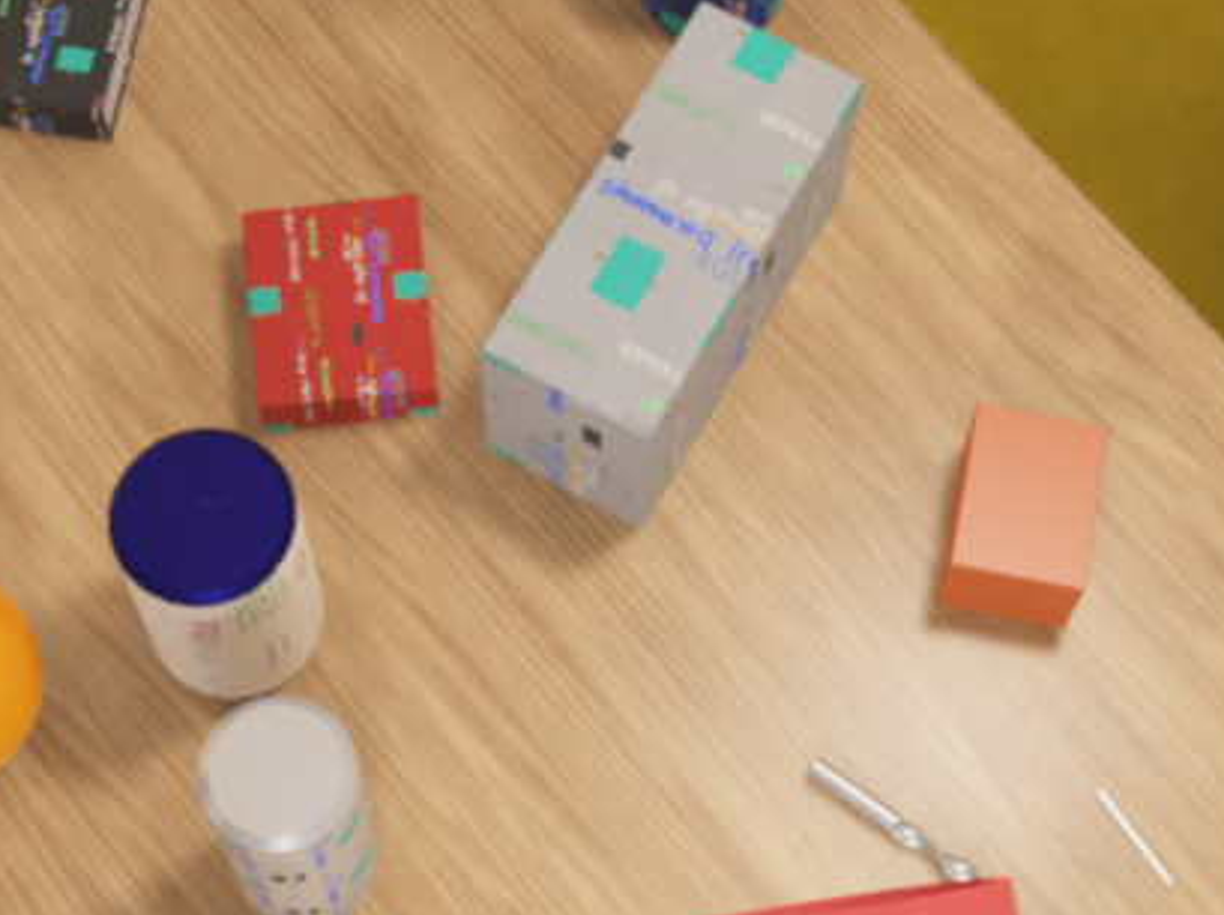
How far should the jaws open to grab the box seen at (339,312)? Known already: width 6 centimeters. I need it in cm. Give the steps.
Actual size = 6.0 cm (as stated)
So the width is 6.0 cm.
